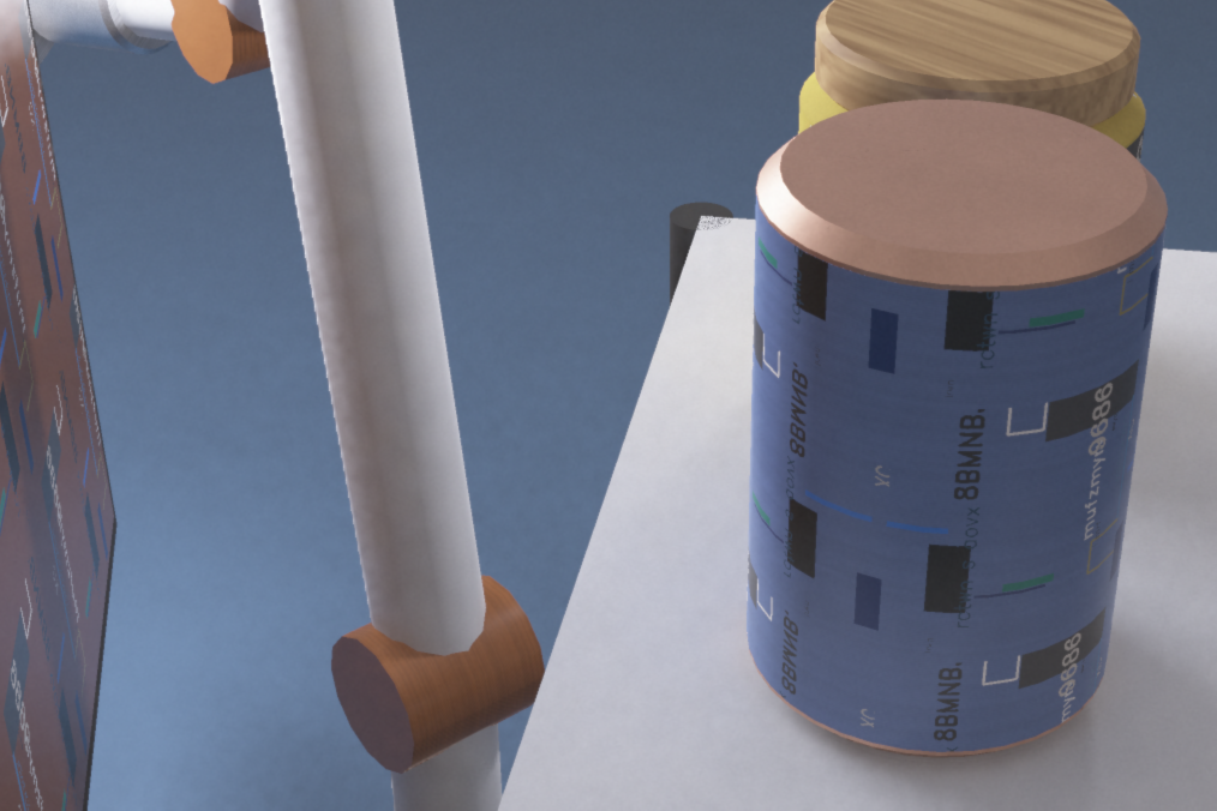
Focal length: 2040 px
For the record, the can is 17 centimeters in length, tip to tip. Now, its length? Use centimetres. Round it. 17 centimeters.
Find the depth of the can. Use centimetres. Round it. 48 centimeters.
